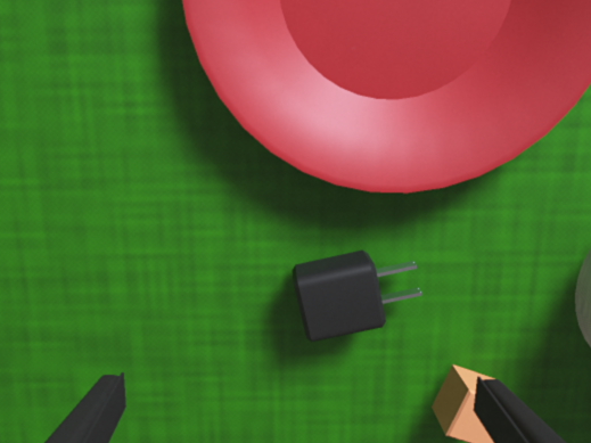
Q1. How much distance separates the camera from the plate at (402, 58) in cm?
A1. 22.2

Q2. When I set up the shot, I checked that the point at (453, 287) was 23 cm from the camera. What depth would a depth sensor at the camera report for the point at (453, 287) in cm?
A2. 23

